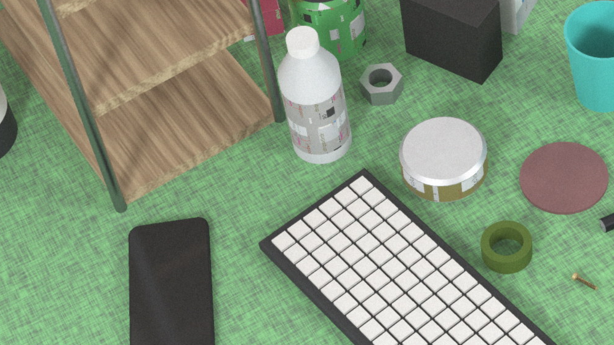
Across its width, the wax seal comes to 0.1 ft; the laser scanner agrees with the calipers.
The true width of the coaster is 0.3 ft.
